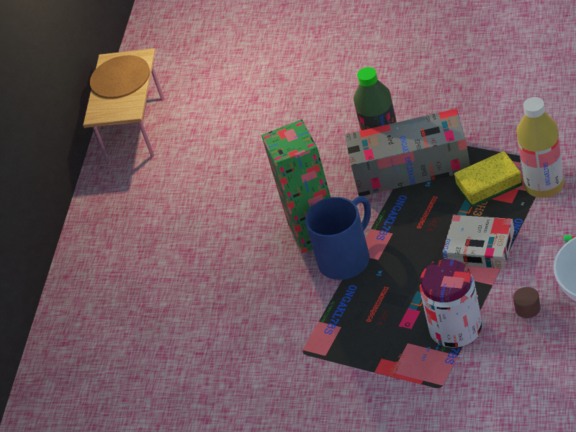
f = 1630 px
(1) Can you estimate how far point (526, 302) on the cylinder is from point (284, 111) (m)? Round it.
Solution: 0.6
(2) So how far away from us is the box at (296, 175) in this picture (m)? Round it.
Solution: 2.4
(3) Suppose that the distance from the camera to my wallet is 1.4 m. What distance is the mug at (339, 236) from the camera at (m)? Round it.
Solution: 2.4
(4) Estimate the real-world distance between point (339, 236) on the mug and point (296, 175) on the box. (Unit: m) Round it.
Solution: 0.1
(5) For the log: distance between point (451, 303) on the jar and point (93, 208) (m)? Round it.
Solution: 0.7
